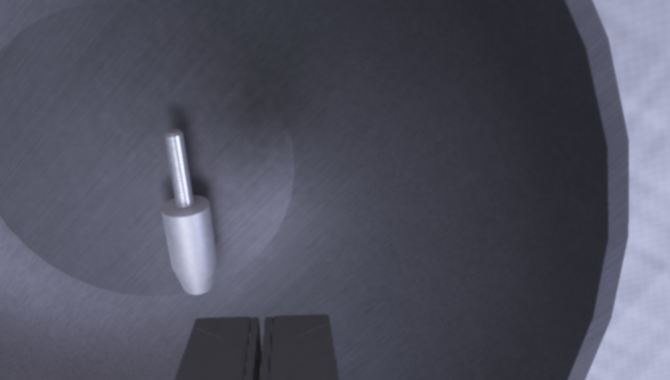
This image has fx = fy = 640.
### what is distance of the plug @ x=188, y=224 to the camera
around 0.141 meters

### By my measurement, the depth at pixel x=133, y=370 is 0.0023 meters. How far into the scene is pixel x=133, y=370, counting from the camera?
It looks closer to 0.165 meters, so I'd double-check that 0.0023 meters.

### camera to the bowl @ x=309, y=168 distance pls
around 0.147 meters

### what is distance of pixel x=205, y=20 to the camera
around 0.132 meters

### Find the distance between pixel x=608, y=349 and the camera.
around 0.177 meters

